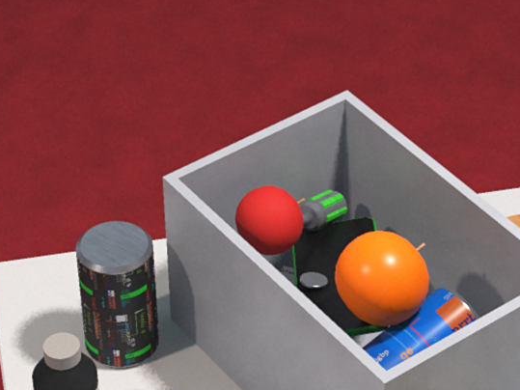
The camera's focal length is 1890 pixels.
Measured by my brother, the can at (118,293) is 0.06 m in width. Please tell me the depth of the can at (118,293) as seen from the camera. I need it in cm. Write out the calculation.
Actual size: about 6.0 cm (from the question)
Endpoints: (80, 297), (155, 291)
Apparent size = sqrt((155 - 80)^2 + (297 - 291)^2) = 75 px
Depth = focal length * actual size / apparent size = 1890 * 6.0 / 75 = 151.2 cm
